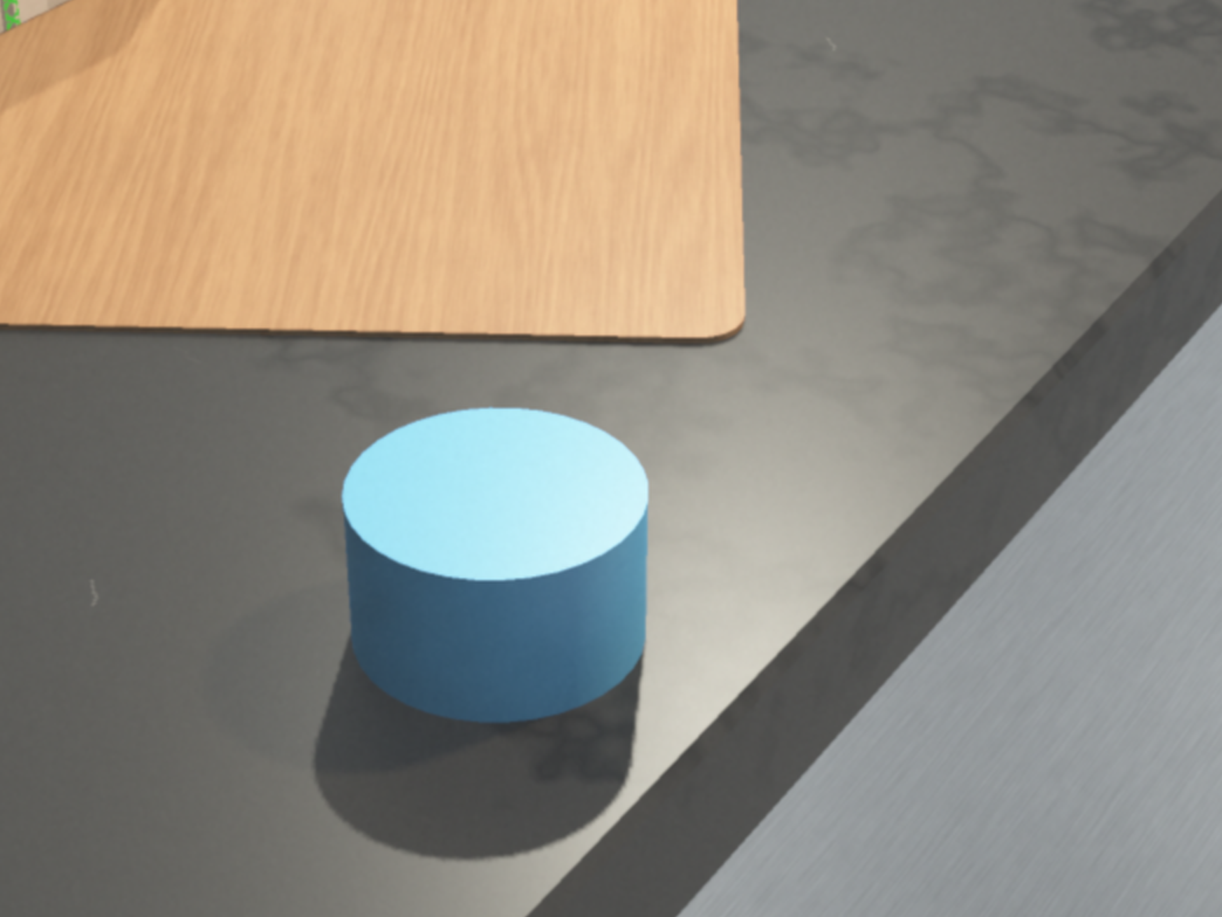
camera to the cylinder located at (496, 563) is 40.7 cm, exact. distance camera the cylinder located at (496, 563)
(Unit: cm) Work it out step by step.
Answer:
Distance ≈ 40.7 cm (as stated)
Answer: 40.7 cm
